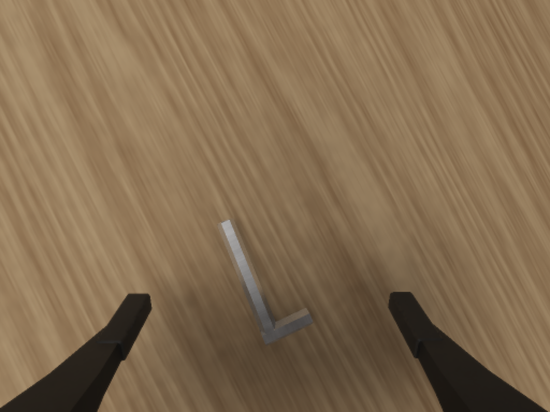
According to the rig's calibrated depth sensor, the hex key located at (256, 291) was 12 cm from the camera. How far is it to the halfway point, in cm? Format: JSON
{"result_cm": 6}
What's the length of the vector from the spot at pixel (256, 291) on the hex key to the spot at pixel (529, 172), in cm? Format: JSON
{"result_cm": 13}
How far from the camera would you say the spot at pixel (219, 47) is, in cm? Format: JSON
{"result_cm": 13.2}
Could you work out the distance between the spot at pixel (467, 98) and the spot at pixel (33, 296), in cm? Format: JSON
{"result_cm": 18.7}
